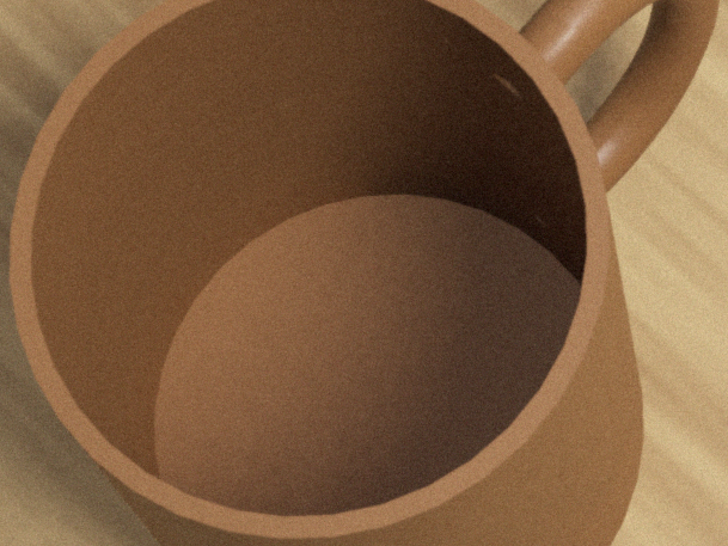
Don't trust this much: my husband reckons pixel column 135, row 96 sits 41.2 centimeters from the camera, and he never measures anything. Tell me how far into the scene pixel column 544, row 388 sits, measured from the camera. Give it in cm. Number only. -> 49
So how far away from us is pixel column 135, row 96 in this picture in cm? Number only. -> 52.5
